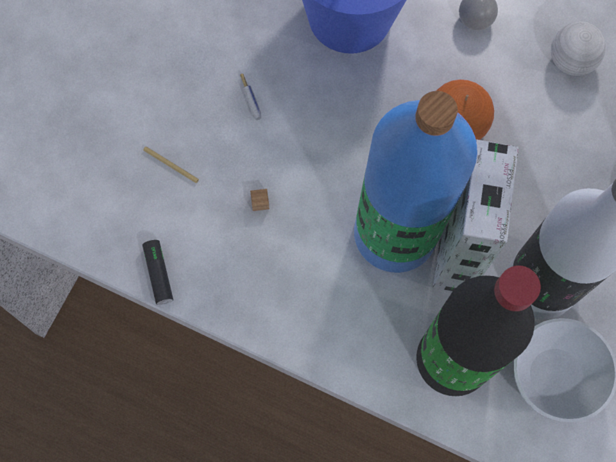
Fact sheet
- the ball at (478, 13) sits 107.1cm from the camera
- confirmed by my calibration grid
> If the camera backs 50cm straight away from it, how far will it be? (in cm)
157.1cm
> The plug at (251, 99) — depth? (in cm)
106.6cm
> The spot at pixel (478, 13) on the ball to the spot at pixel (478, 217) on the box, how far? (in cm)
32.2cm
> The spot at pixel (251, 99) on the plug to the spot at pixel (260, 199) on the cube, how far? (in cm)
11.8cm
